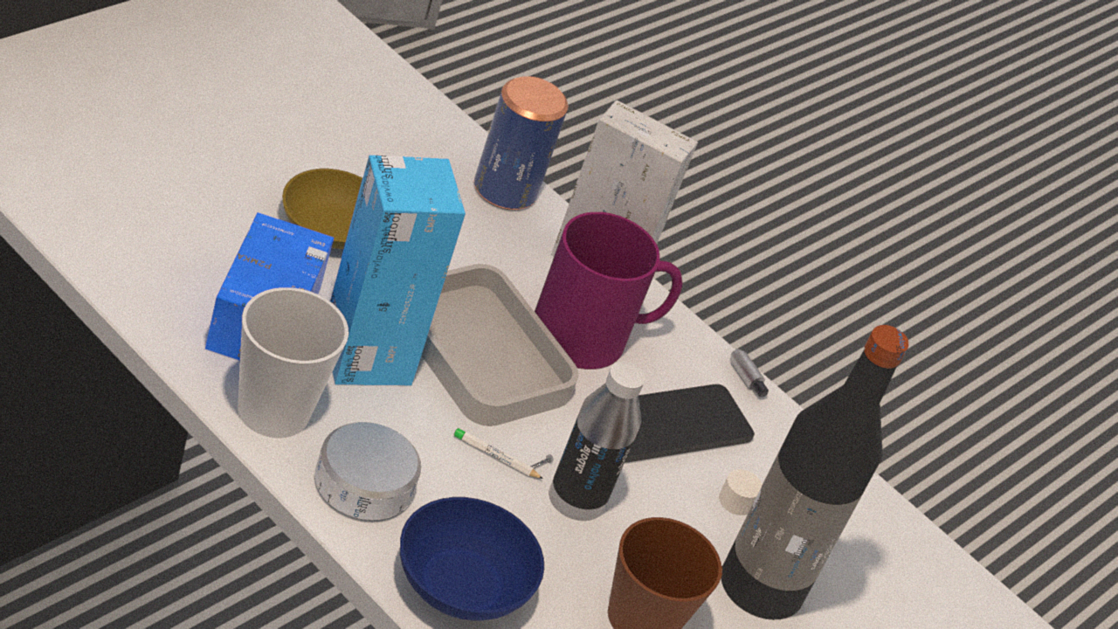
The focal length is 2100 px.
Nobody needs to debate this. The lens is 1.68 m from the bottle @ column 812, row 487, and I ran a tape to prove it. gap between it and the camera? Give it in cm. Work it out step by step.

Depth ≈ 168.0 cm (from the question)
So the depth is 168.0 cm.
